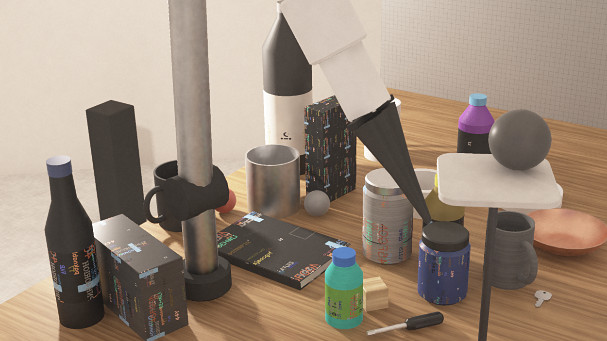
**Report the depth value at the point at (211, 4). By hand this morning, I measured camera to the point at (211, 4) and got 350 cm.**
350 cm

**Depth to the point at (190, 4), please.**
about 99.9 cm

